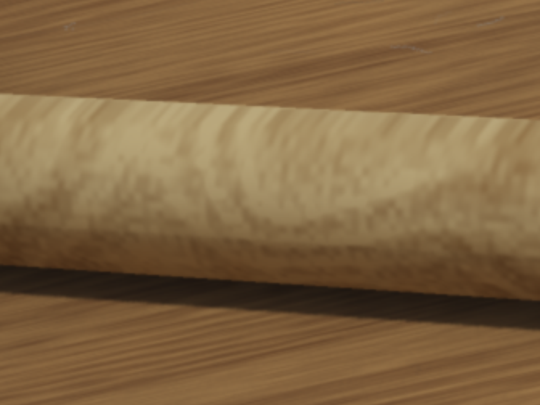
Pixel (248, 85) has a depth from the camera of 63.5 centimetres.
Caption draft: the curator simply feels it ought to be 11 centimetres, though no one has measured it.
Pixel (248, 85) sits 63.5 centimetres from the camera.
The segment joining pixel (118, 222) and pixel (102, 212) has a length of 0.3 centimetres.
